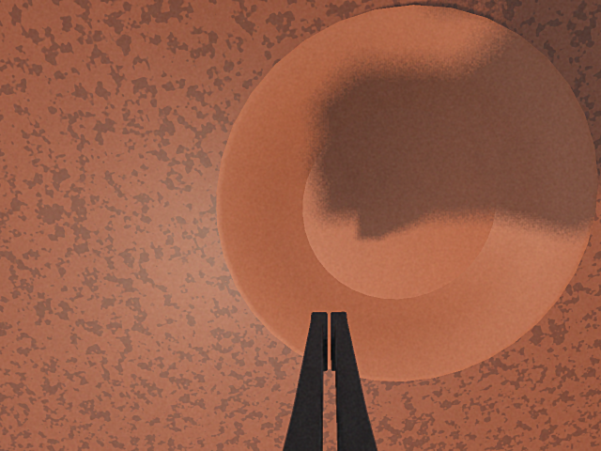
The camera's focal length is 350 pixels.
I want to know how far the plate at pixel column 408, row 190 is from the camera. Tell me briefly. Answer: Depth: 7.5in.
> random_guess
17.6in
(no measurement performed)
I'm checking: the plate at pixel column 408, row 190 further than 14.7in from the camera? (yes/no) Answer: No
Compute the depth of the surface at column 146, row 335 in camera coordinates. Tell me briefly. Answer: The camera is 9in from the surface at column 146, row 335.
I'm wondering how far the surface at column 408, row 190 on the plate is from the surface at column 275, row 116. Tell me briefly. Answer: roughly 3.2in
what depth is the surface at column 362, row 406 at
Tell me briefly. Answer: Roughly 3.2in from the viewpoint.
